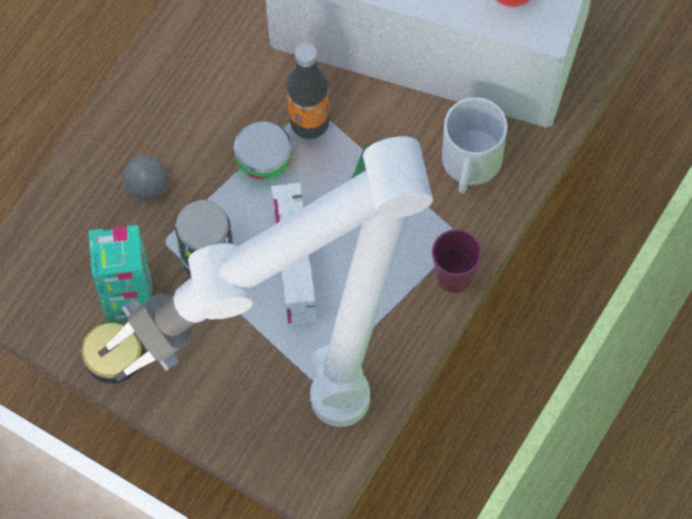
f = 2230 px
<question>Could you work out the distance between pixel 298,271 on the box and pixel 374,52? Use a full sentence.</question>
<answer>The segment joining pixel 298,271 on the box and pixel 374,52 has a length of 0.37 metres.</answer>
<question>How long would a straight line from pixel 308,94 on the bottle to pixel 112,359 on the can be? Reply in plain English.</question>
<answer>Straight-line distance, pixel 308,94 on the bottle to pixel 112,359 on the can: 0.47 metres.</answer>
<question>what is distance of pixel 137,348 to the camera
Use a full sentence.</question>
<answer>Relative to the camera, pixel 137,348 sits at a depth of 3.2 metres.</answer>
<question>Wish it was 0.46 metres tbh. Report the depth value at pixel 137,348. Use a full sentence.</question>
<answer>Seen from the camera, pixel 137,348 lies at a depth of 3.2 metres.</answer>
